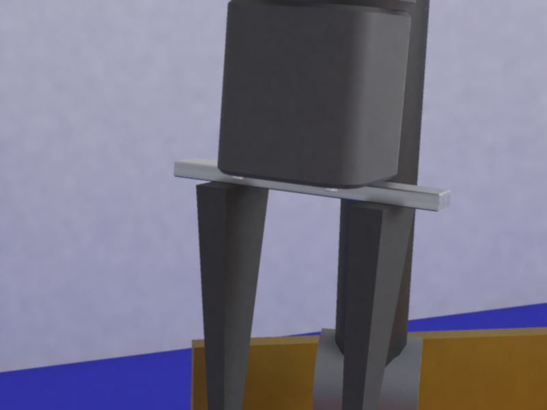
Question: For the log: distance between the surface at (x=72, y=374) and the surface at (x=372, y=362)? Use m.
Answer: Roughly 2.99 m.

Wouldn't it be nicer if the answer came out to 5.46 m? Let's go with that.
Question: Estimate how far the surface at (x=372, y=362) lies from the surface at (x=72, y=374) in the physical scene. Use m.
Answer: Roughly 2.99 m.

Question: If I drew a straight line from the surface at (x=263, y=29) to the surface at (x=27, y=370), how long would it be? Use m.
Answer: Roughly 3.07 m.

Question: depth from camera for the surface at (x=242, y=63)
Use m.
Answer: Roughly 0.38 m.

